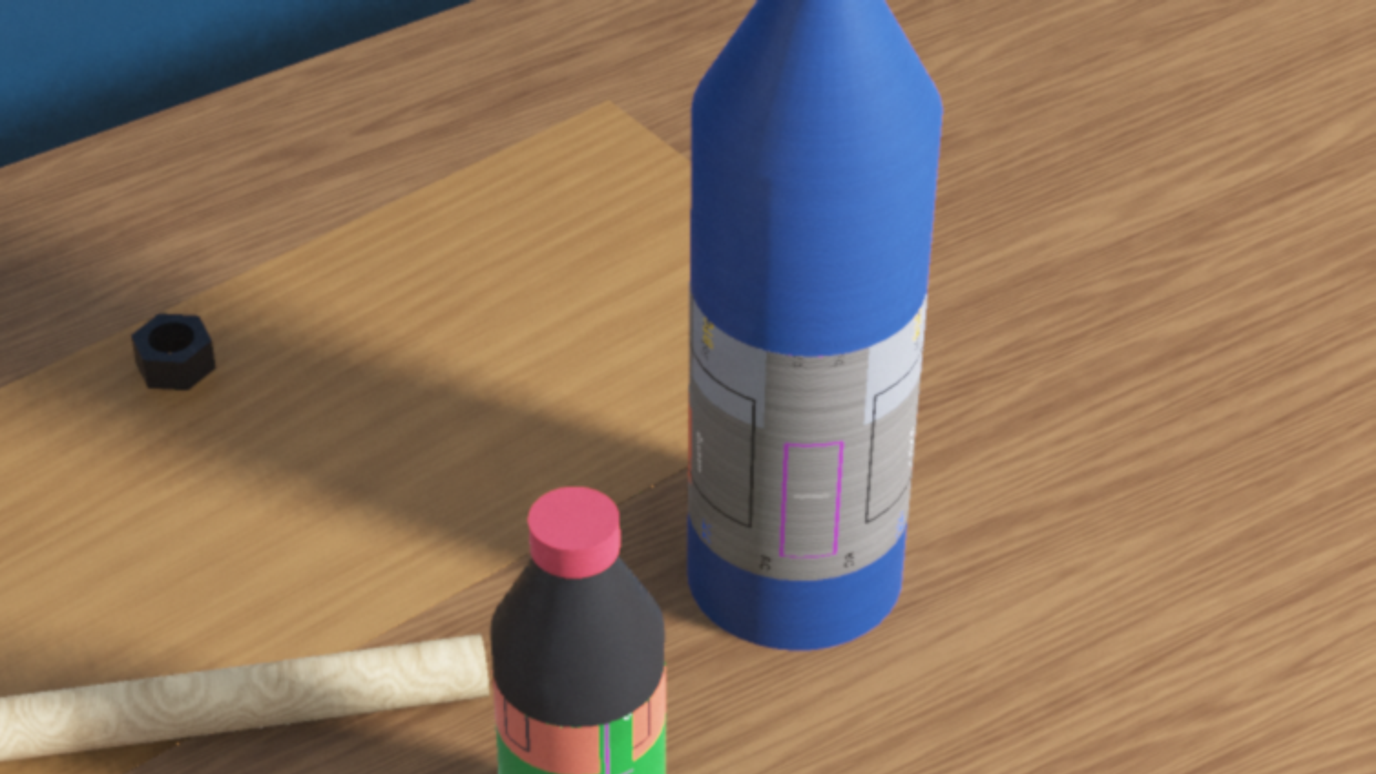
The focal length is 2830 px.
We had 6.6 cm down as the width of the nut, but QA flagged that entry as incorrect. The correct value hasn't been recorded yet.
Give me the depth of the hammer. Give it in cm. 108.8
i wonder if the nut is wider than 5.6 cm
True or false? false
